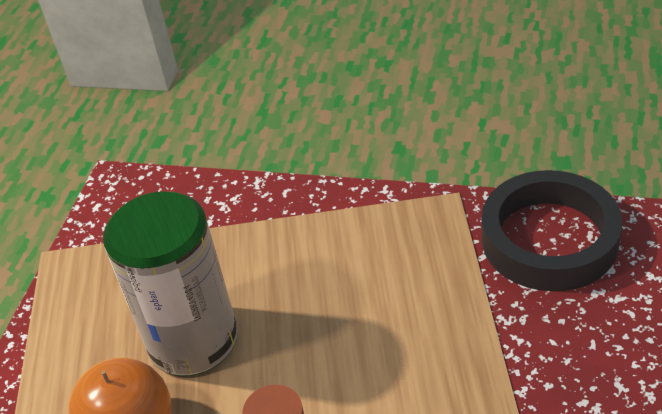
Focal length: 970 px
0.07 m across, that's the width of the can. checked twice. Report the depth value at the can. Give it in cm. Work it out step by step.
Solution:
Physical size ≈ 7.0 cm (from the question)
Edges: (124, 297), (221, 269)
Apparent size = √((221 - 124)² + (297 - 269)²) = 101 px
Distance from the camera = focal length × physical size / apparent size = 970 × 7.0 / 101 = 67.2 cm
